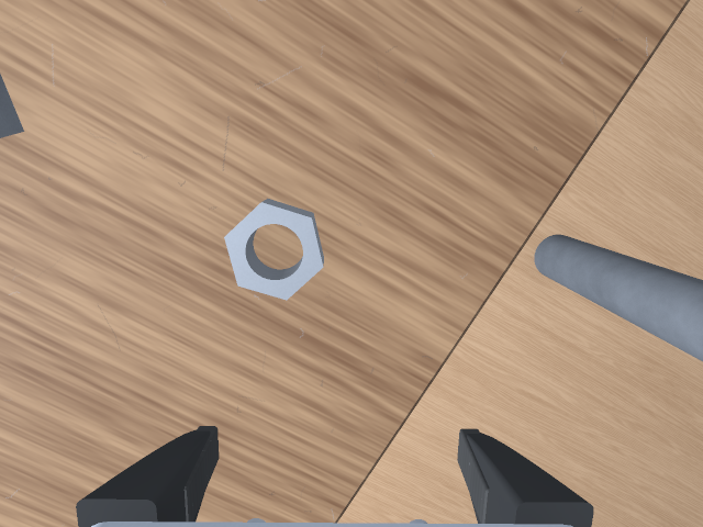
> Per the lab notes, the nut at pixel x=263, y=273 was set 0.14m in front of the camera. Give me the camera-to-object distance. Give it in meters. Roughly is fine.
0.14m
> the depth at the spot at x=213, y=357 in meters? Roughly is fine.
about 0.16m
